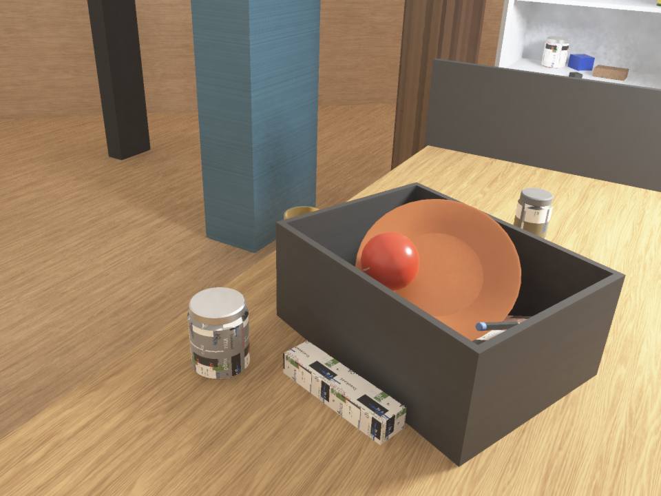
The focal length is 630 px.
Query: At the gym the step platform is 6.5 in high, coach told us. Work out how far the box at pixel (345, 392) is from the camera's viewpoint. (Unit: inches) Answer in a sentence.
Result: It's roughly 32 in from the lens.
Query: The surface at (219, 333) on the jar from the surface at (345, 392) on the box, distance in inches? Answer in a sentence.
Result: My estimate is 7 in.
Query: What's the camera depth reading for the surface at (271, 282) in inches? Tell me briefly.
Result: Approximately 44 in.
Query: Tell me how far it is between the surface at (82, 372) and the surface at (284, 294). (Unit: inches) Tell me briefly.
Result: roughly 43 in
